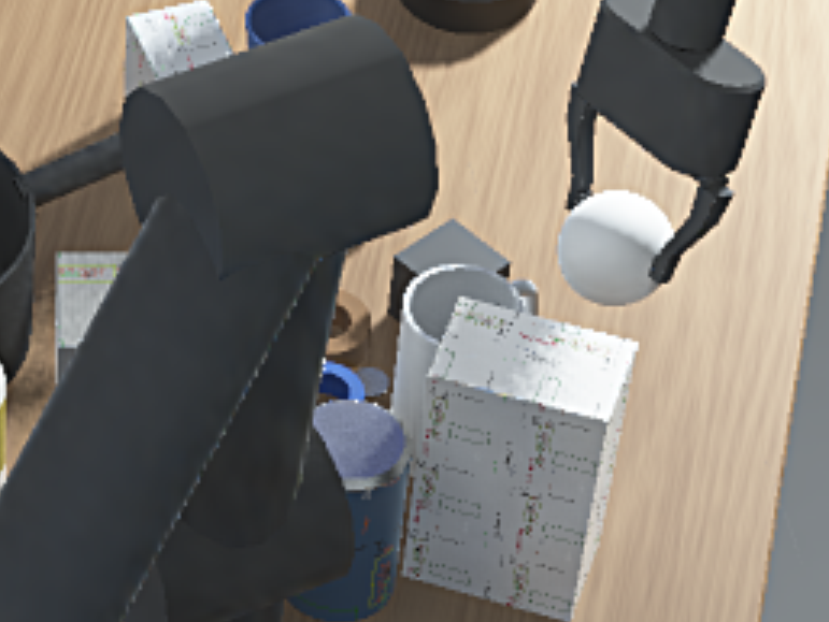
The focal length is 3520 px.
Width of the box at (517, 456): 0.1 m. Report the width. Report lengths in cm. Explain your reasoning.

Real size = 10.0 cm (from the question)
Answer: 10.0 cm
